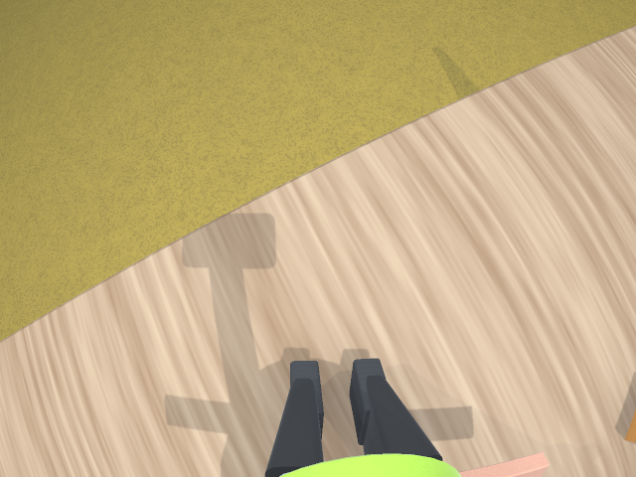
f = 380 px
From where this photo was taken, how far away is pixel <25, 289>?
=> 118.5 centimetres
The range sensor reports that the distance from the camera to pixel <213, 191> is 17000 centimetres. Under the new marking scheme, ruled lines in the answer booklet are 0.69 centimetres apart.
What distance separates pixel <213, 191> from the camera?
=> That 17000 centimetres doesn't fit this picture. I'd estimate 122.4 centimetres.
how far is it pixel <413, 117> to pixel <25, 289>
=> 160.6 centimetres
